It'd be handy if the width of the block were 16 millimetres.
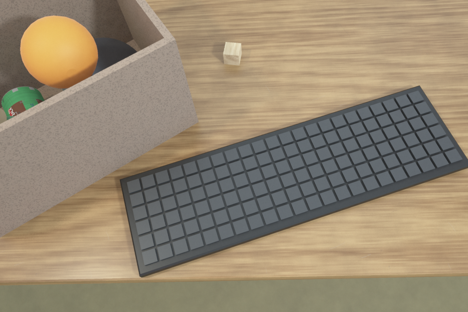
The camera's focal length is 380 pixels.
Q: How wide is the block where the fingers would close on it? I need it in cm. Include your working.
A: Depth ≈ 57.0 cm
Edges: (223, 52), (241, 54)
Size in pixels = √((241 − 223)² + (54 − 52)²) = 18 px
Real size = depth × size in pixels / focal length = 57.0 × 18 / 380 = 2.7 cm
